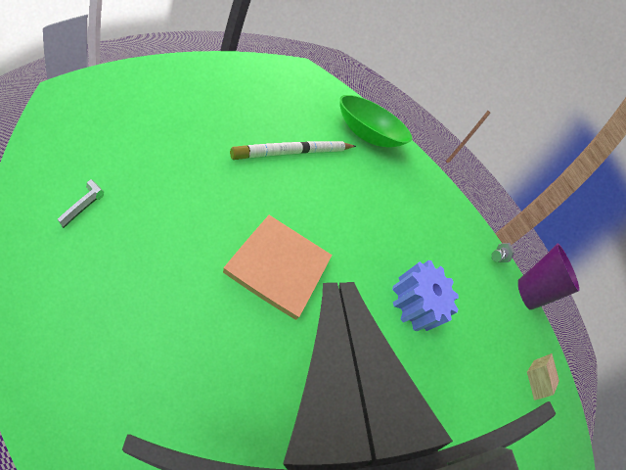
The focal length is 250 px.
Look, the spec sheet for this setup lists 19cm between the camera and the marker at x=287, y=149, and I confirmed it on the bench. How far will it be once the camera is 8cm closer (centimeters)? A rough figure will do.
11cm
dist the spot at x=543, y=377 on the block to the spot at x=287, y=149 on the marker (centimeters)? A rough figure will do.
34cm
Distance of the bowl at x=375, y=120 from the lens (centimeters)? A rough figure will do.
30cm
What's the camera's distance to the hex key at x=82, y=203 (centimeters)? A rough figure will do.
10cm
